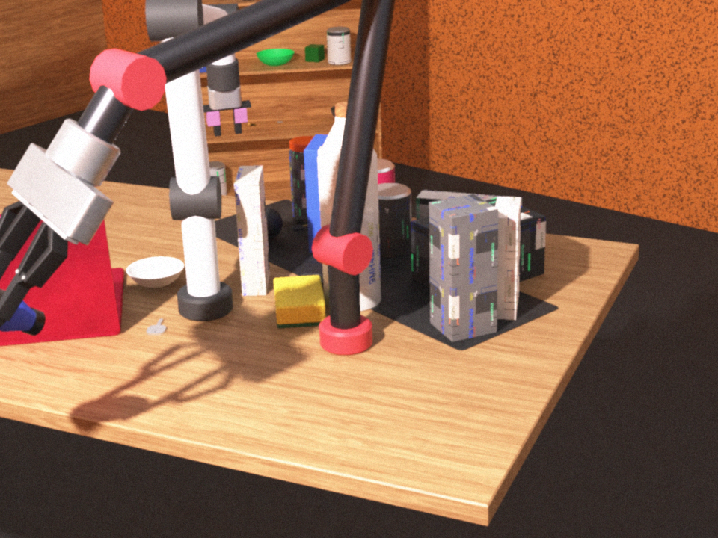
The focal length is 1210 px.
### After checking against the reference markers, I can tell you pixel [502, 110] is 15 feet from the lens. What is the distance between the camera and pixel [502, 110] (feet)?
15 feet.

